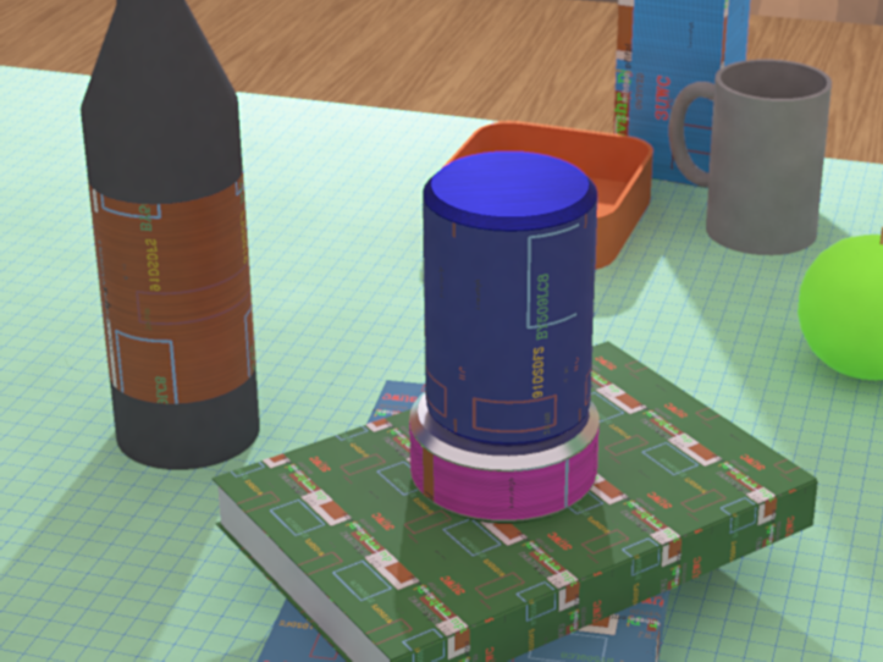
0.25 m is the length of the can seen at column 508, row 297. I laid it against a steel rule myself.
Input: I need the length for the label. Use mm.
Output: 250 mm
